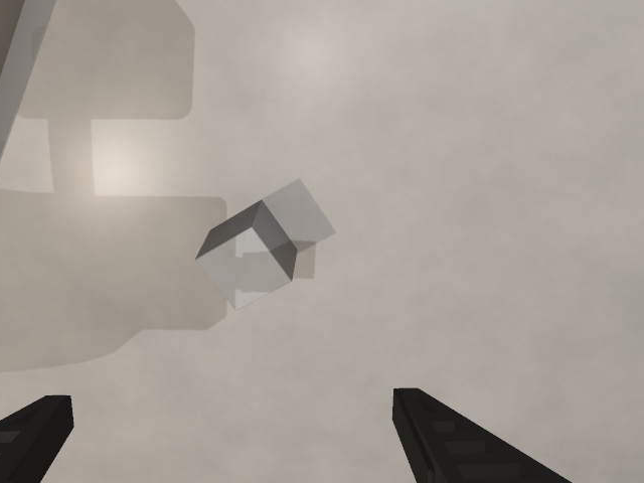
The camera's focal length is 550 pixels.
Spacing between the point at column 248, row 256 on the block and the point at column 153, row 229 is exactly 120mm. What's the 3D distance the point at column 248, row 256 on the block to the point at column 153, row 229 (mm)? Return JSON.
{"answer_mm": 120}
